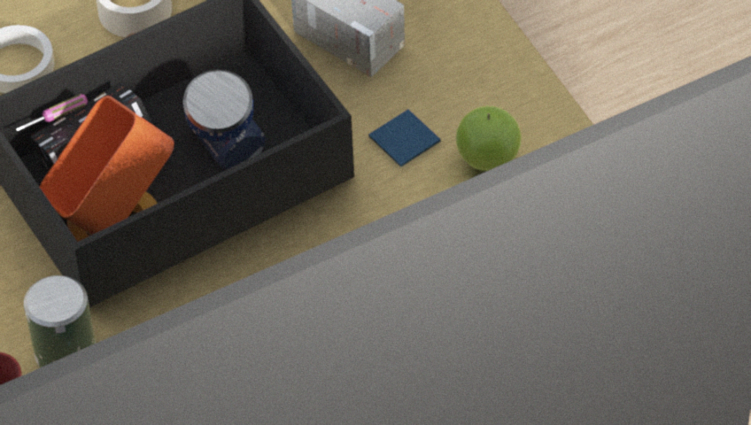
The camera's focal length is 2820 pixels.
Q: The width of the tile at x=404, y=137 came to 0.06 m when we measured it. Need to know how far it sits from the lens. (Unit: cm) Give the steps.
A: True size = 6.0 cm (from the question)
Opposite edges: (384, 151), (424, 125)
Size in the image = sqrt((424 - 384)^2 + (151 - 125)^2) = 48 px
Depth = focal length * true size / size in the image = 2820 * 6.0 / 48 = 352.5 cm
